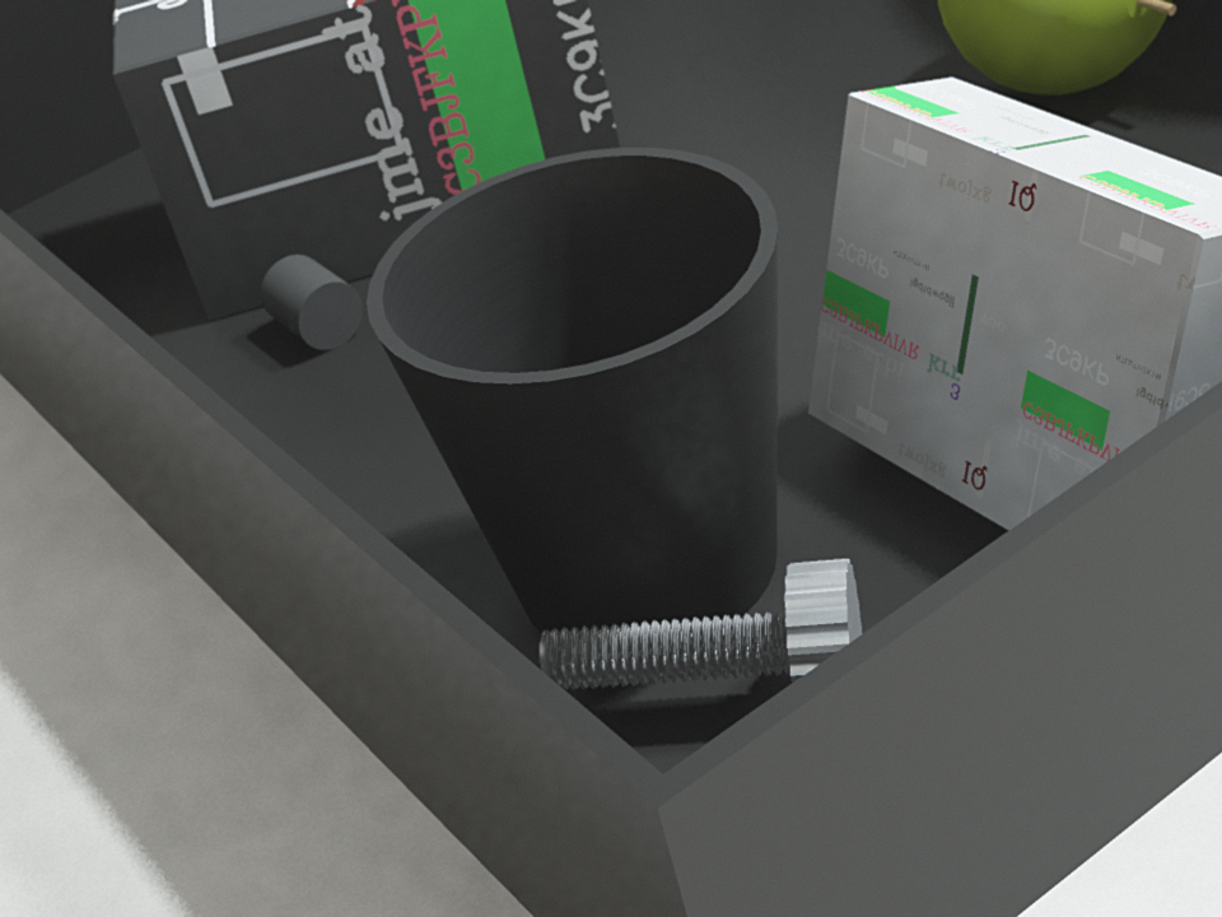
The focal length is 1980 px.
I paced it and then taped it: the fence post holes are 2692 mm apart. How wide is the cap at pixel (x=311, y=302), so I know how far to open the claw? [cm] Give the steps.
Distance ~ 49.4 cm
Opposite edges: (291, 330), (331, 273)
Size in the image = sqrt((331 - 291)**2 + (330 - 273)**2) = 70 px
Physical size = distance * size in the image / focal length = 49.4 * 70 / 1980 = 1.7 cm
